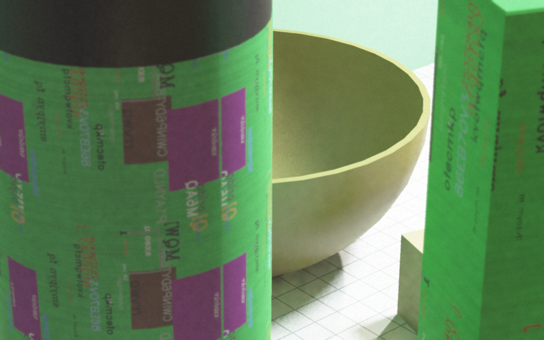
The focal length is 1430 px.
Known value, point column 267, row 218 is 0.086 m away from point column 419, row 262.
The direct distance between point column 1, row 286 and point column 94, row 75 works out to 0.067 m.
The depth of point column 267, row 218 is 0.331 m.
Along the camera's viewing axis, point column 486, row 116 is 0.274 m out.
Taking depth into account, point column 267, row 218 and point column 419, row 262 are 0.086 m apart.
